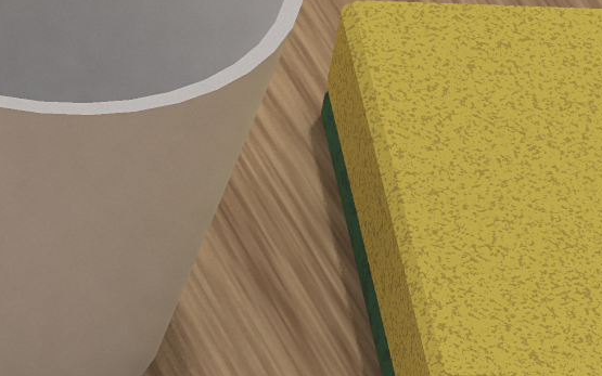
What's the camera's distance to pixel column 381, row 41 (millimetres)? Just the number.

839

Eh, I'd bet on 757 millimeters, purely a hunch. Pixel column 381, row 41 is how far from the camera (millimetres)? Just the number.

839

